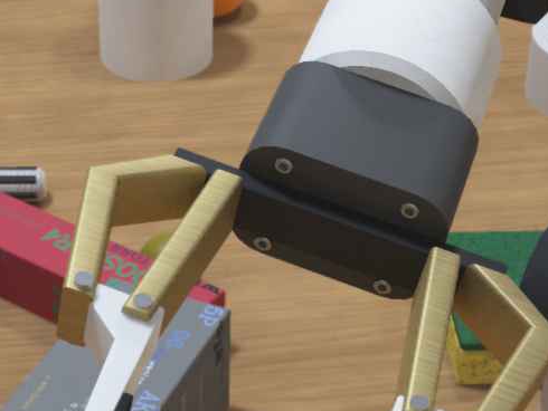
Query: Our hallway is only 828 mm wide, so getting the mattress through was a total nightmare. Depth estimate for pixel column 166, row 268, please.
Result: The depth is 397 mm.
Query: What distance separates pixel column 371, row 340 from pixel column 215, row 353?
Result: Somewhere around 131 mm.
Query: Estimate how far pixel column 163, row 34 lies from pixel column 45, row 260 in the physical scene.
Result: Roughly 288 mm in a straight line.
